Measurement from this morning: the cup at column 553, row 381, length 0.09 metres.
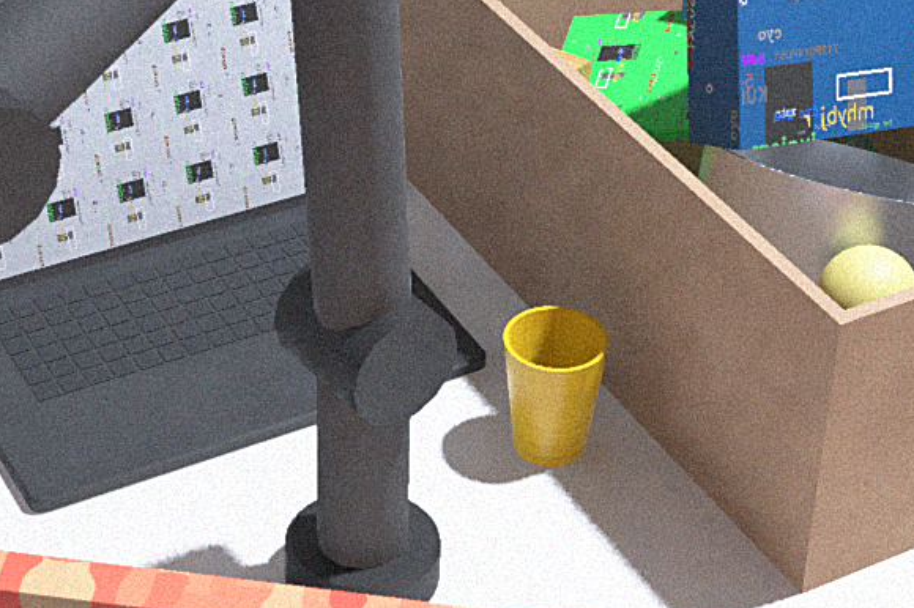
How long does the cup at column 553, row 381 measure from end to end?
0.09 metres
